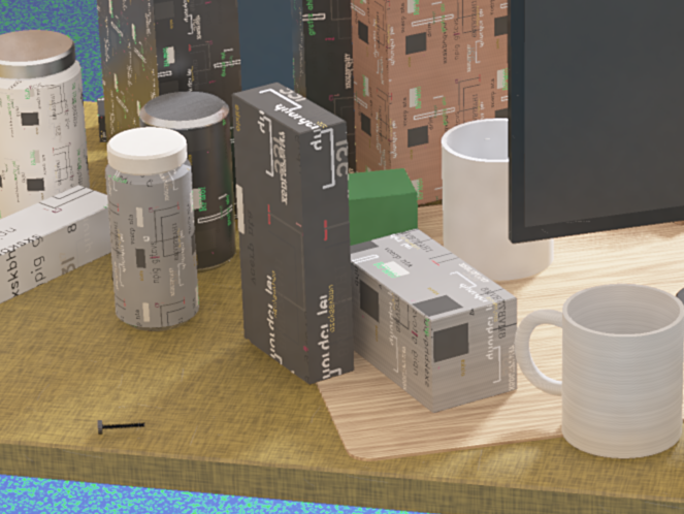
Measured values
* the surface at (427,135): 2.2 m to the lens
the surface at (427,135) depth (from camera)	2.2 m
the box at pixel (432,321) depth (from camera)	1.88 m
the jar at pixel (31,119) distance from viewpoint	2.16 m
